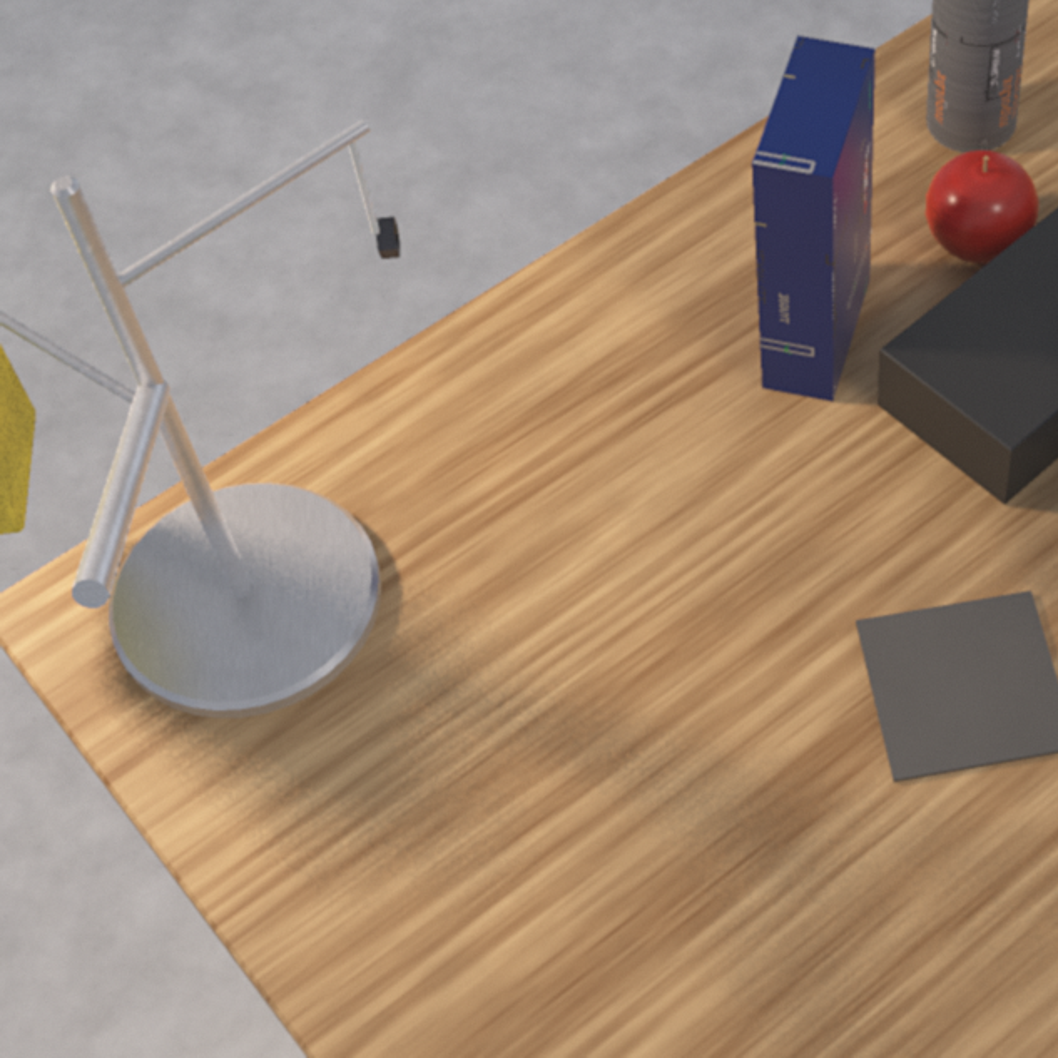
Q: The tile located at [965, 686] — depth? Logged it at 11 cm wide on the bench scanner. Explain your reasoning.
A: Physical span ~ 11.0 cm (from the question)
Edge pixels: (874, 701), (1054, 669)
Span in the image = sqrt((1054 - 874)**2 + (701 - 669)**2) = 183 px
Focal length ~ 2100 px
Distance from the camera = focal length * physical span / span in the image = 2100 * 11.0 / 183 = 126.2 cm
